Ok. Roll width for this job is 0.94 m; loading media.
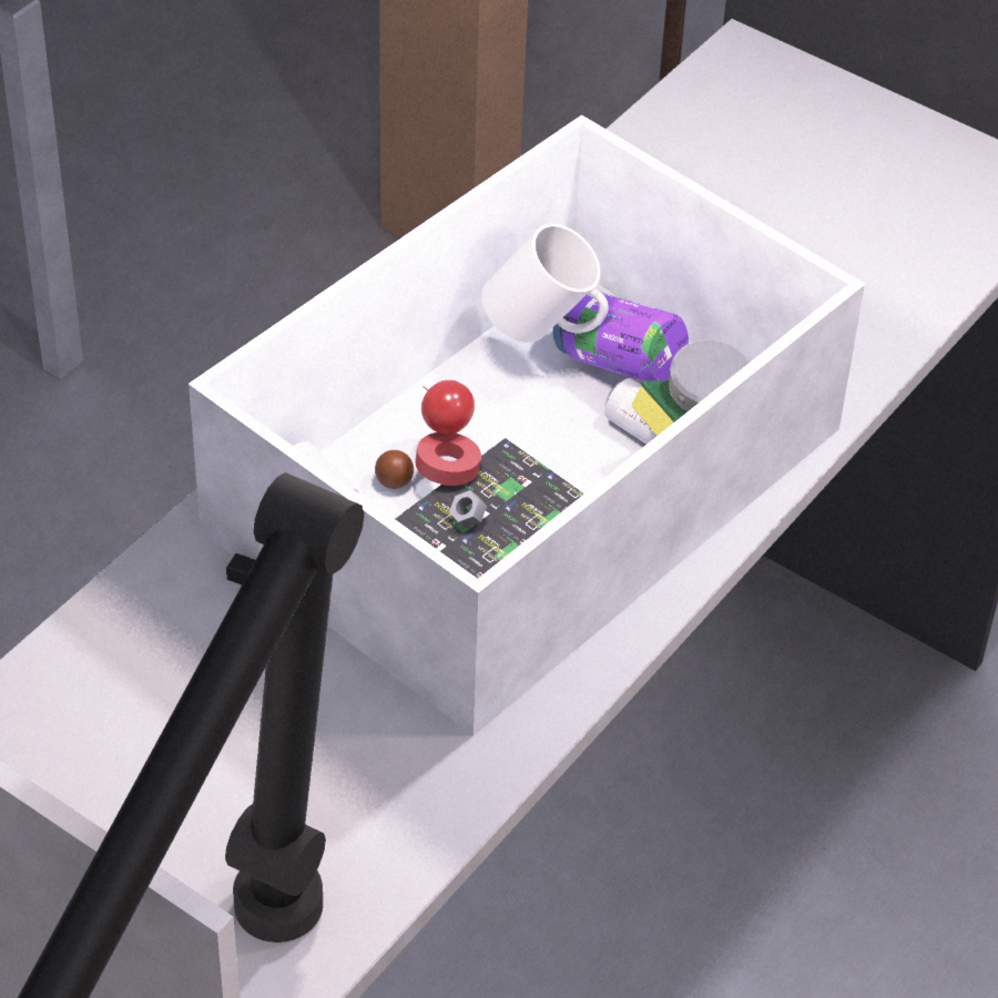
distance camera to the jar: 2.91 m
